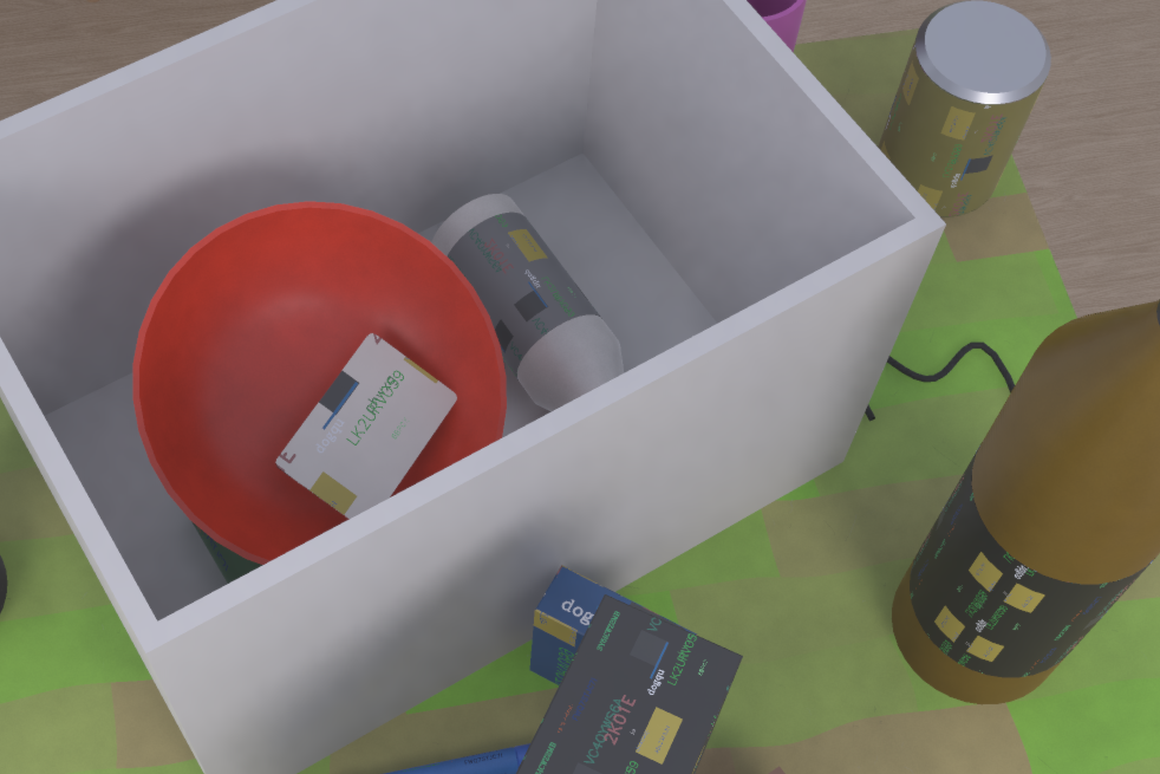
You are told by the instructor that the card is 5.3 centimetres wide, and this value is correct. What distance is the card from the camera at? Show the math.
True span = 5.3 cm (your figure)
Opposite edges: (323, 398), (411, 463)
Span in pixels = sqrt((411 - 323)**2 + (463 - 398)**2) = 109 px
Focal length ~ 1630 px
Distance = focal length * true span / span in pixels = 1630 * 5.3 / 109 = 79.3 cm
